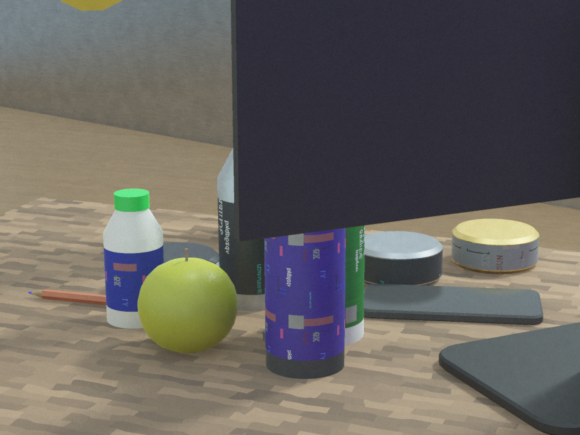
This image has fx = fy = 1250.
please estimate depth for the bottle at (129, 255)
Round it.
1.05 m.

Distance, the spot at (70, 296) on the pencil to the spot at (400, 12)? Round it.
0.47 m.

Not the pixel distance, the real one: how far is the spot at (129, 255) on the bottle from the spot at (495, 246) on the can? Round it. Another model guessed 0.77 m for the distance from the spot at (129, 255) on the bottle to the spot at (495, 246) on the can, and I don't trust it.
0.36 m.

